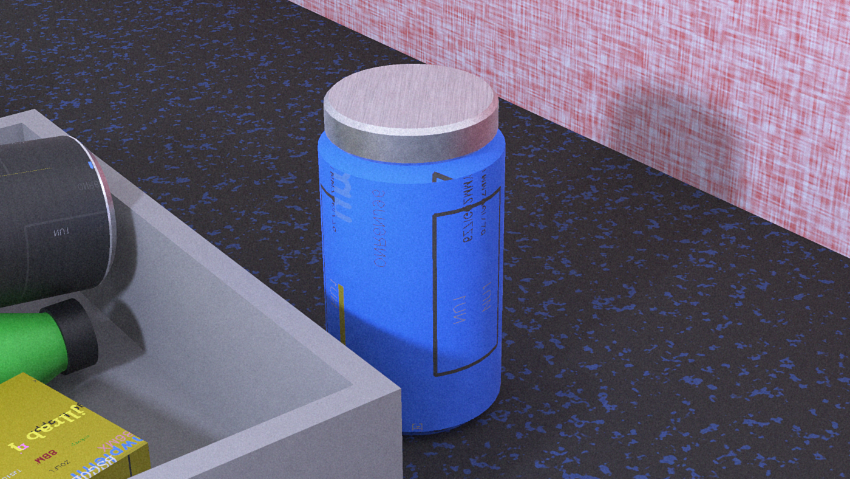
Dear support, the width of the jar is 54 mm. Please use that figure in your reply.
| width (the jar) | 54 mm |
